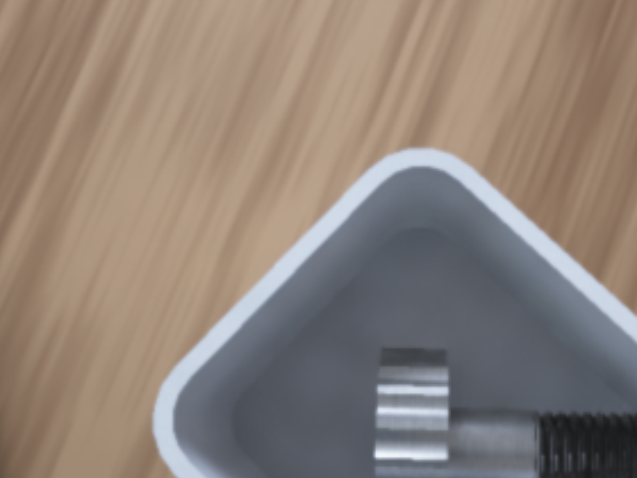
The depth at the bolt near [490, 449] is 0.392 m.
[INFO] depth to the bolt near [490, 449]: 0.392 m.
